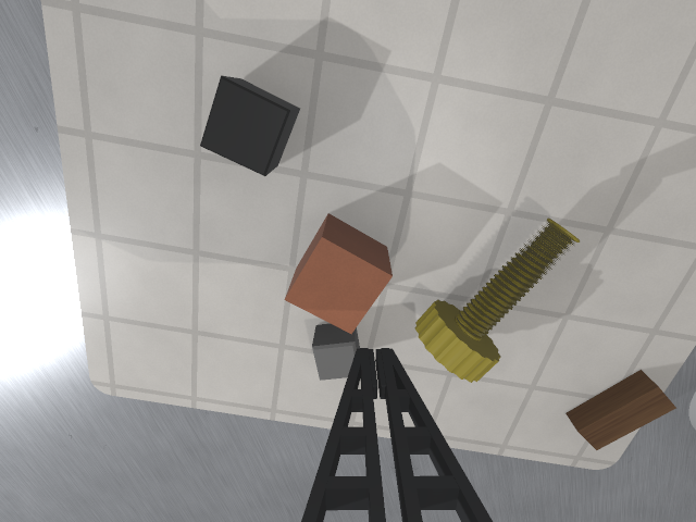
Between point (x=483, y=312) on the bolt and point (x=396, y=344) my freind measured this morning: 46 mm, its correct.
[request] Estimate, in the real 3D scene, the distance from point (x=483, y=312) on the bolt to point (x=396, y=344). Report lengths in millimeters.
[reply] 46 mm
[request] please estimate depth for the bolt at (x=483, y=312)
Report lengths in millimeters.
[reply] 138 mm
